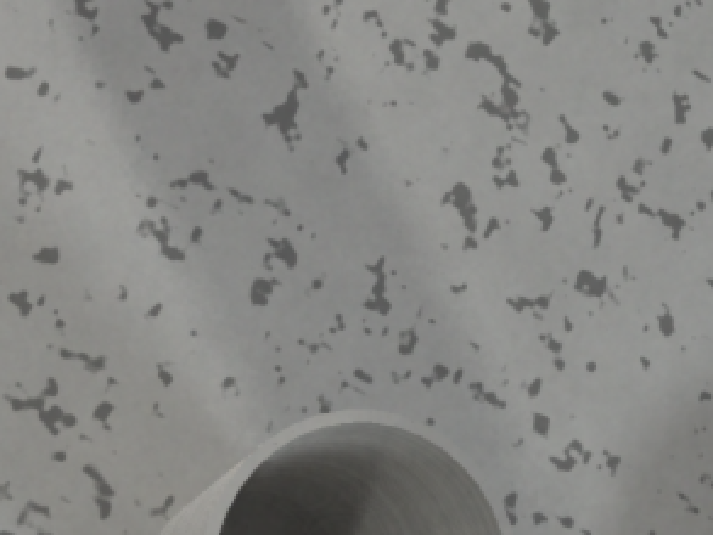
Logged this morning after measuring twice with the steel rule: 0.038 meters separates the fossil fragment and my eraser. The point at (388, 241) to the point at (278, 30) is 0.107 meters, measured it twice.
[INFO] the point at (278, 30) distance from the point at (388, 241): 0.107 meters
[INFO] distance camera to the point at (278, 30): 0.678 meters
